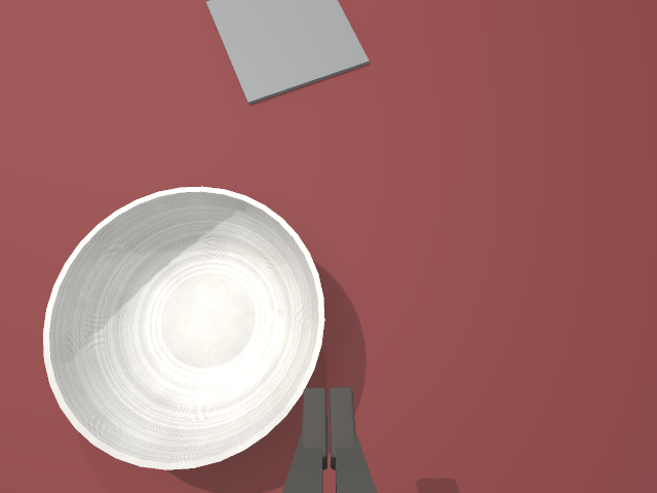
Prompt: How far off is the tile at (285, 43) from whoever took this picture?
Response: about 276 millimeters

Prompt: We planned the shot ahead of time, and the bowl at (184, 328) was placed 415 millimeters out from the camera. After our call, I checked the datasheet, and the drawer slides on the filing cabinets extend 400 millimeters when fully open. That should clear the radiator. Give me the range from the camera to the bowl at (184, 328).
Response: 415 millimeters

